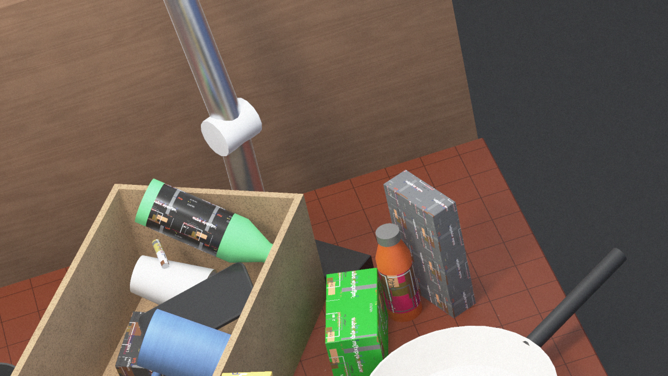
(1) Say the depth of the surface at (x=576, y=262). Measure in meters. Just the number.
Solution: 4.55
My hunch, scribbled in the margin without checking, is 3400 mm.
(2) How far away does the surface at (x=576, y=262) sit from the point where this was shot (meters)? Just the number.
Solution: 4.55
